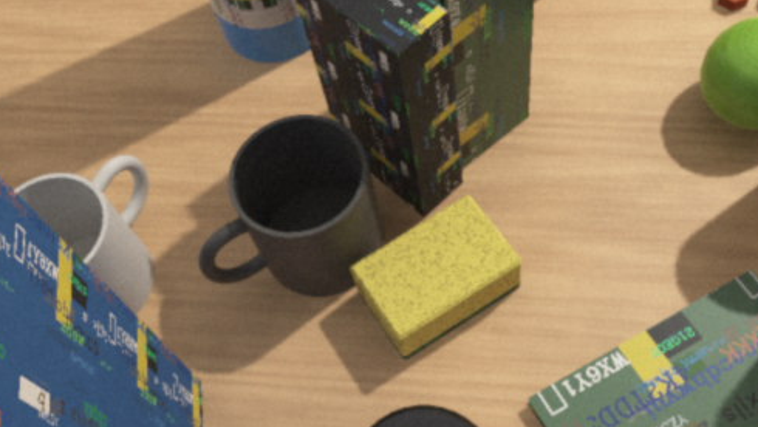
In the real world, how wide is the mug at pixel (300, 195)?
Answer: 0.094 m
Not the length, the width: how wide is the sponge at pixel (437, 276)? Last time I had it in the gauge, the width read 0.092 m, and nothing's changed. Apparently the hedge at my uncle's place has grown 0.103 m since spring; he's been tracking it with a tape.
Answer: 0.092 m
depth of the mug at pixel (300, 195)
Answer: 0.626 m
